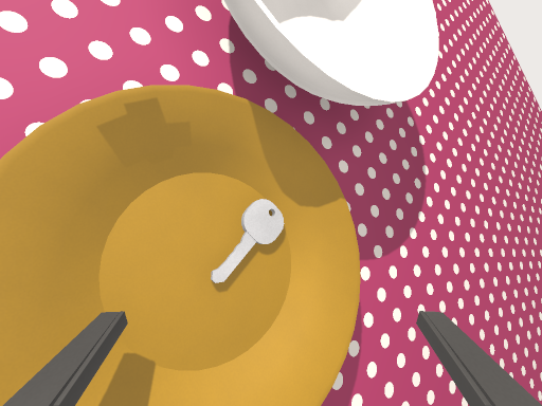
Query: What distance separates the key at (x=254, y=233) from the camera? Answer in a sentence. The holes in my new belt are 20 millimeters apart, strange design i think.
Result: It's roughly 130 millimeters from the lens.
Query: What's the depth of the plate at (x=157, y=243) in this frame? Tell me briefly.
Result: 110 millimeters from the camera.
